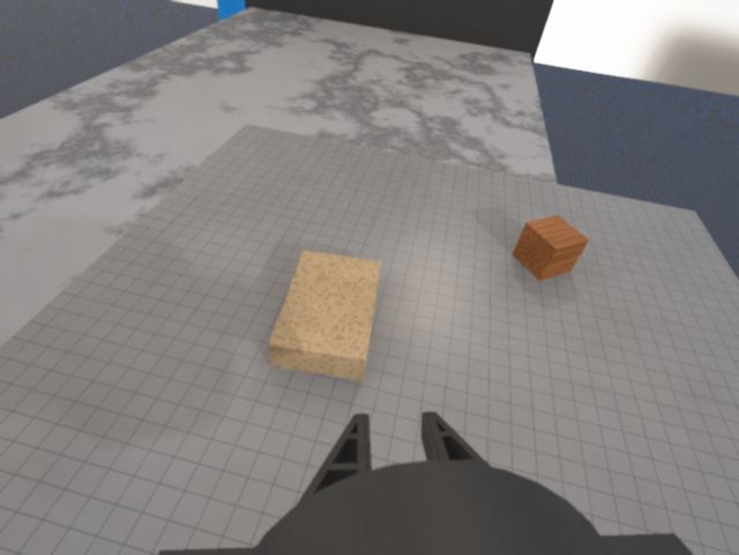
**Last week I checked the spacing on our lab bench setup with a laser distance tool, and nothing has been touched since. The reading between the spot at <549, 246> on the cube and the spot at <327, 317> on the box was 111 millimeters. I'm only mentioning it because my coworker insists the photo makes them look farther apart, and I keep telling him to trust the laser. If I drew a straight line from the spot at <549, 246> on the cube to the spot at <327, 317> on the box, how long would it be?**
111 millimeters, going by the figure you gave.

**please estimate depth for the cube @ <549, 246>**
The depth is 195 millimeters.

